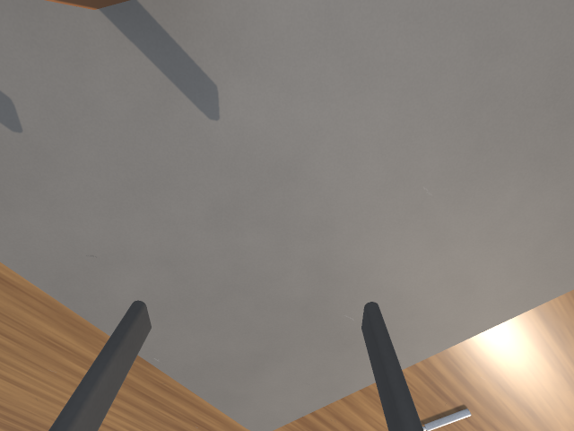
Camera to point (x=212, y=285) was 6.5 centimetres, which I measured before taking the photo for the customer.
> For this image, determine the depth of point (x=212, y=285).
6.5 centimetres
